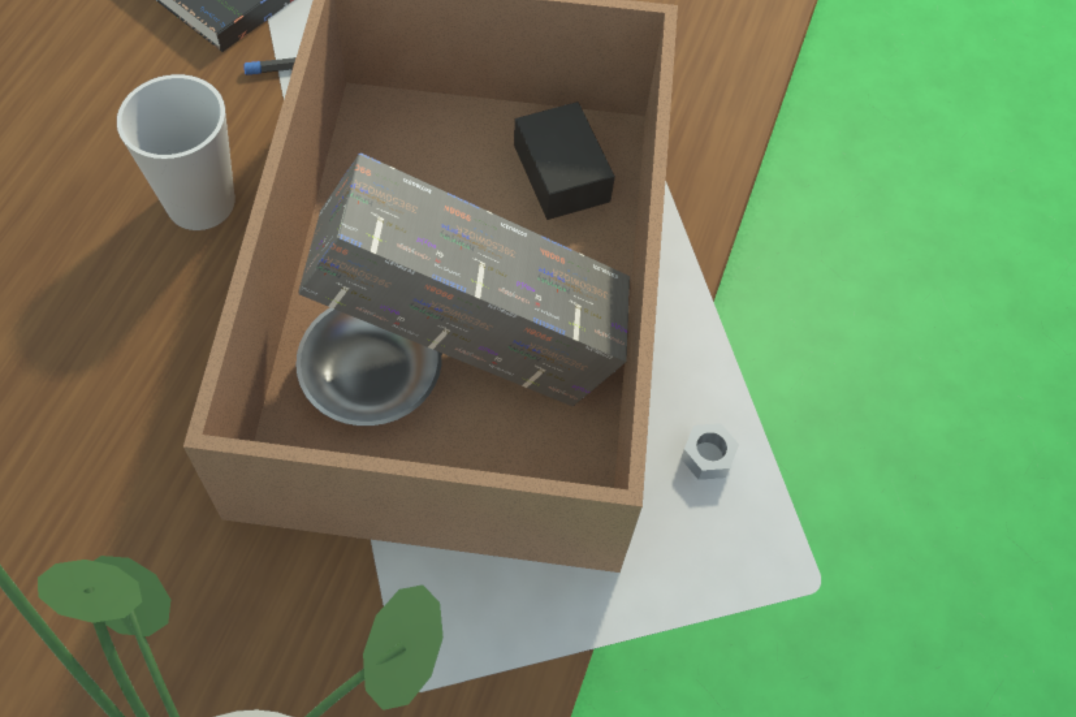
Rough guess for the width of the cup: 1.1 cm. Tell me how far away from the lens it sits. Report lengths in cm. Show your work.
Real span ≈ 6.7 cm
Edge pixels: (144, 176), (225, 126)
Apparent span = √((225 − 144)² + (176 − 126)²) = 95 px
Focal length ≈ 1190 px
Depth = focal length × real span / apparent span = 1190 × 6.7 / 95 = 83.9 cm
